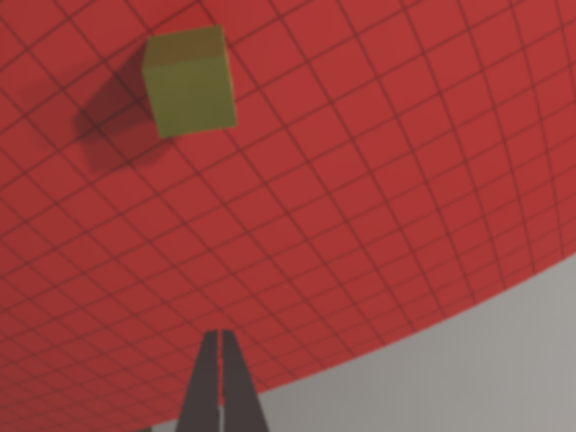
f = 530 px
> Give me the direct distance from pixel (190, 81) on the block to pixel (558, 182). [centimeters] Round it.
Approx. 23 cm.
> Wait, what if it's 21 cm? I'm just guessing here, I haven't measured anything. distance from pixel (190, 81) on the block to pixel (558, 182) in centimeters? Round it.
Approx. 23 cm.
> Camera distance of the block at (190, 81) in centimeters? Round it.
Approx. 18 cm.
